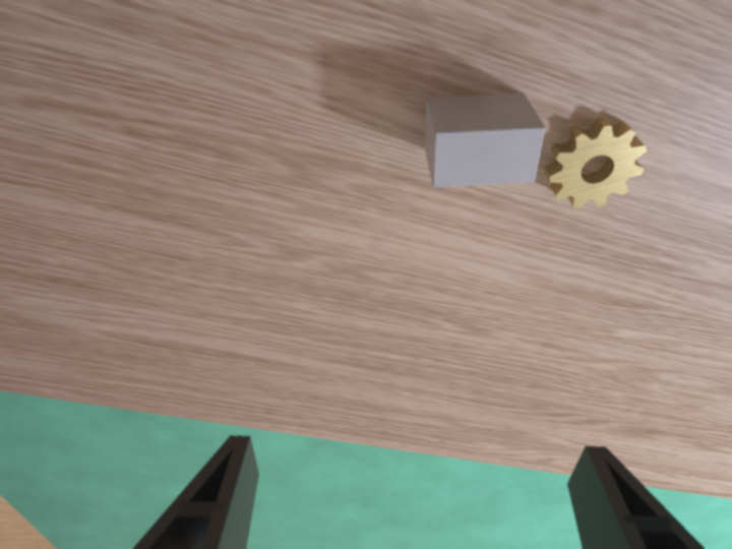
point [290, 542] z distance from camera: 18 inches
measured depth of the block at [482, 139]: 6.7 inches
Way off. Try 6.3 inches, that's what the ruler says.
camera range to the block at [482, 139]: 6.3 inches
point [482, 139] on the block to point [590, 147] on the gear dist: 2 inches
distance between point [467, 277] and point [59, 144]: 6.8 inches
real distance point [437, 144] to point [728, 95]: 4.3 inches
